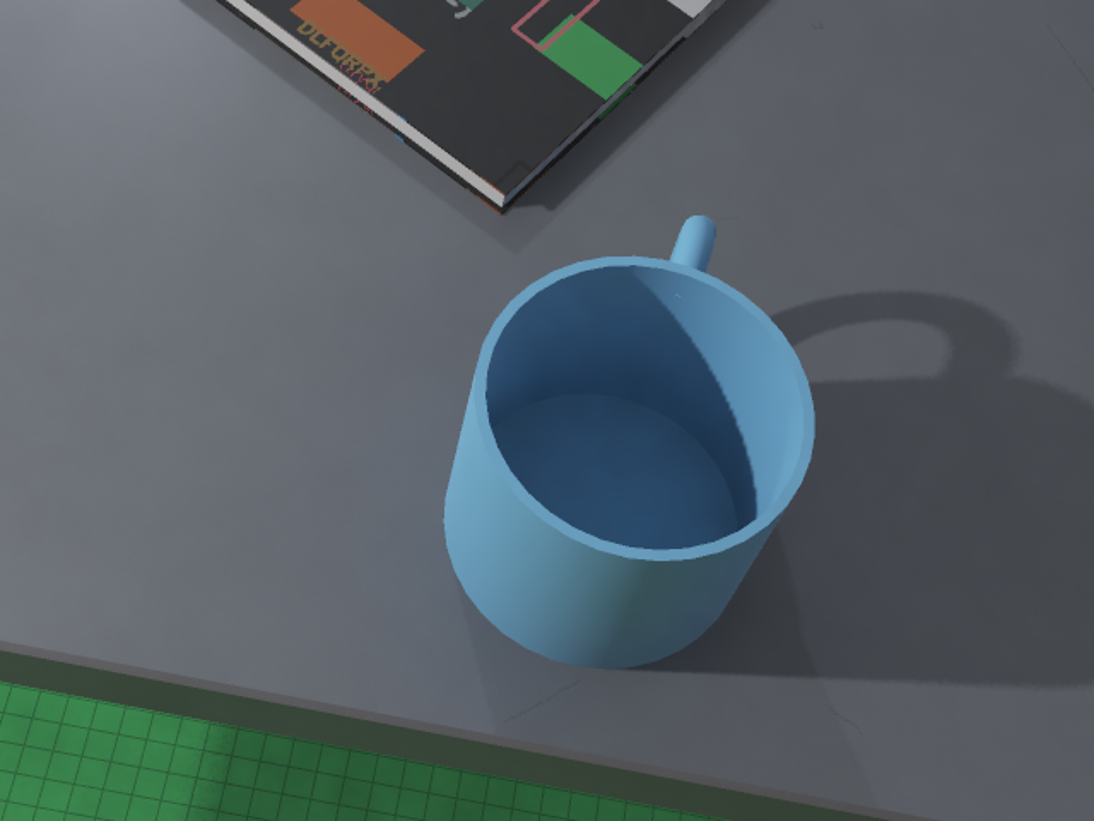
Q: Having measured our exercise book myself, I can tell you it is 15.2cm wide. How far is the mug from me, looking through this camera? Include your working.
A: Actual size ≈ 11.4 cm
Endpoints: (452, 563), (792, 349)
Size in the image = sqrt((792 - 452)^2 + (563 - 349)^2) = 402 px
Focal length ≈ 1830 px
Depth = focal length * actual size / size in the image = 1830 * 11.4 / 402 = 51.9 cm
